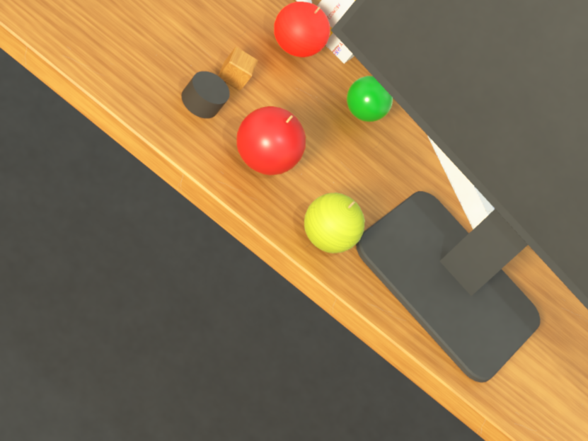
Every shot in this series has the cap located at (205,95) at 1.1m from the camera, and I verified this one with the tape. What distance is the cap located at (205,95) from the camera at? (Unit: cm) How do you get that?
Depth = 110.0 cm (from the question)
No estimate is needed, so the answer is 110.0 cm.
